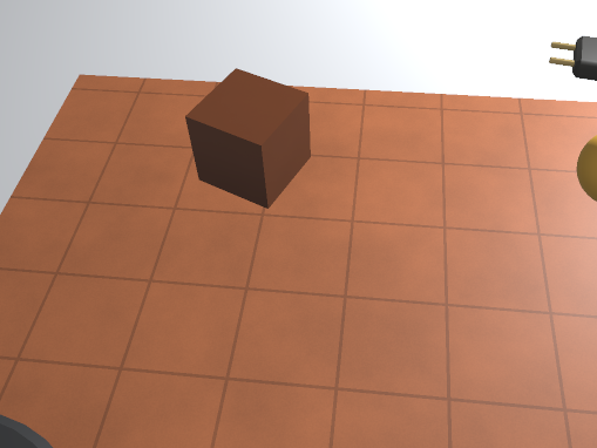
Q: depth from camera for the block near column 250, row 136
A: Depth: 0.336 meters.
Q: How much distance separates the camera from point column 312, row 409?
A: Approximately 0.289 meters.
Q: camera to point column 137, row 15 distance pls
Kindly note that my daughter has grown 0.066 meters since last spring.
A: Its depth is about 0.507 meters.
